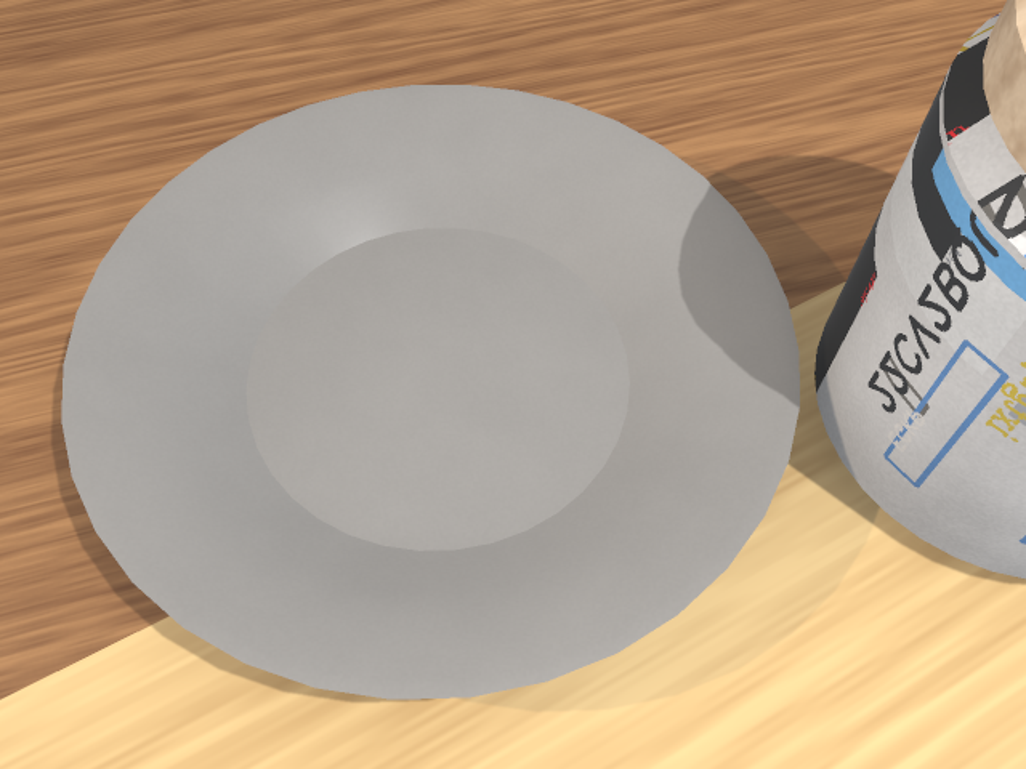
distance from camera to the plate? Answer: 213 mm
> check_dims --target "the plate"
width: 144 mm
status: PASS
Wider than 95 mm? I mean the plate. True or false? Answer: True
